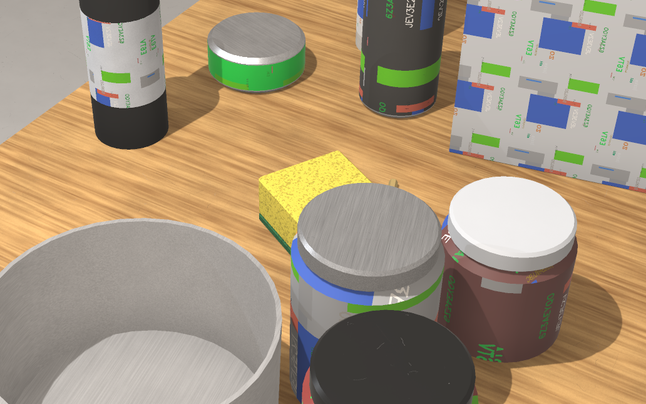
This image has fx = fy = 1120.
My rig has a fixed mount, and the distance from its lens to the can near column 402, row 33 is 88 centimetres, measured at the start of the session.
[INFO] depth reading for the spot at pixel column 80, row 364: 70.6 centimetres.
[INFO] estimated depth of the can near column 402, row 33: 88 centimetres.
